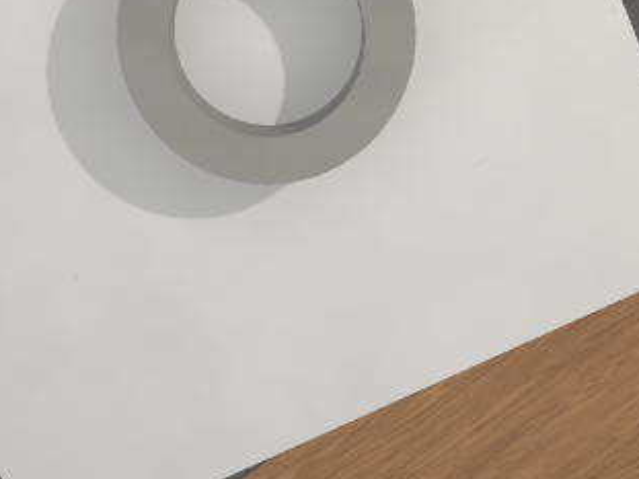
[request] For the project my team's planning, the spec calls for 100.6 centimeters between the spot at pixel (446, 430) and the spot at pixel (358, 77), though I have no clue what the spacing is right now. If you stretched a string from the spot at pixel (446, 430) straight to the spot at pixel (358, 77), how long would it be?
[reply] 83.4 centimeters
